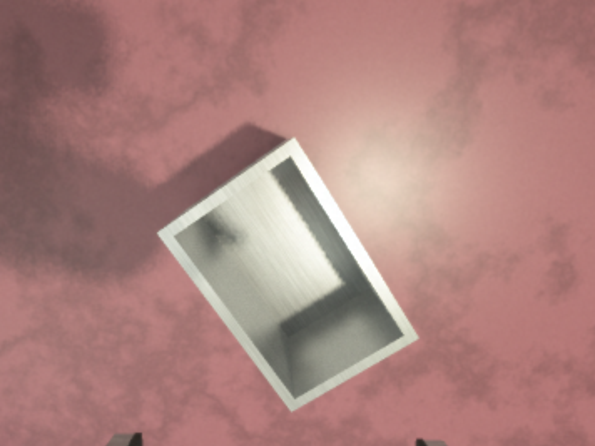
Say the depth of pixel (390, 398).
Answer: 34.2 cm
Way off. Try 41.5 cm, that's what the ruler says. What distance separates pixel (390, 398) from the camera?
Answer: 41.5 cm
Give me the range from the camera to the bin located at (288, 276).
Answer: 38.5 cm
